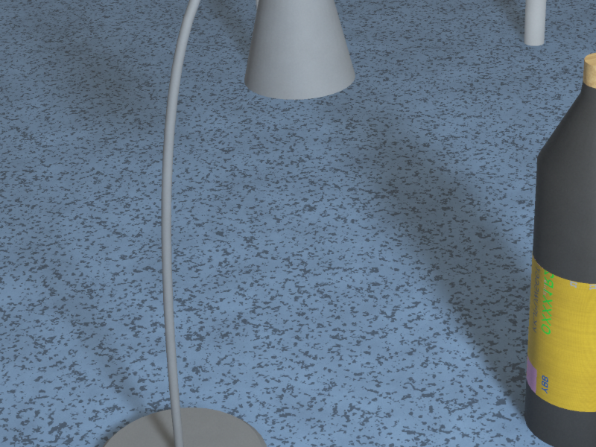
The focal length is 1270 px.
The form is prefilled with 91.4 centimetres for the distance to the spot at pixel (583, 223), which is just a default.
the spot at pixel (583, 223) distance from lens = 90 centimetres
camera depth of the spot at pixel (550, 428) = 99.7 centimetres
